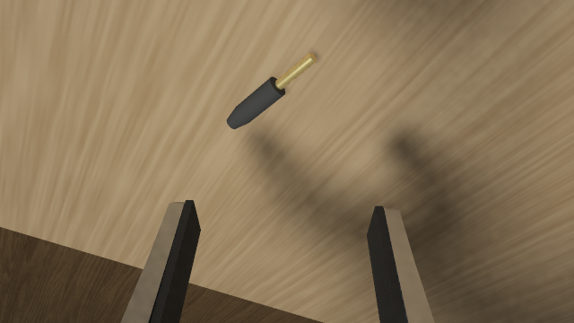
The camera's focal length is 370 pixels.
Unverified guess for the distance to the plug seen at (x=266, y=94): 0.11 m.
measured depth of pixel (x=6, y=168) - 0.18 m
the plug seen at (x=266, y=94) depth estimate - 0.14 m
